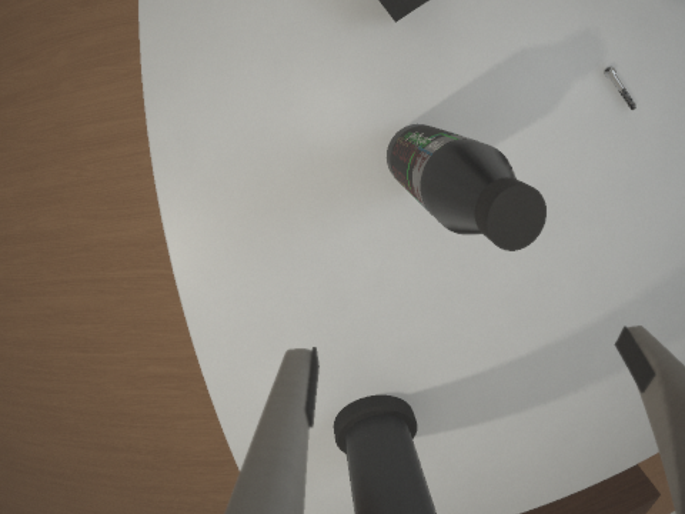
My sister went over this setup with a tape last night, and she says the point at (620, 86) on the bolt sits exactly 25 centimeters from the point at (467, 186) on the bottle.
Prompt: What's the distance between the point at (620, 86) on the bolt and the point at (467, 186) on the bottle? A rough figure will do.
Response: 25 centimeters

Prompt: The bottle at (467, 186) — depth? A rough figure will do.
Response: 17 centimeters

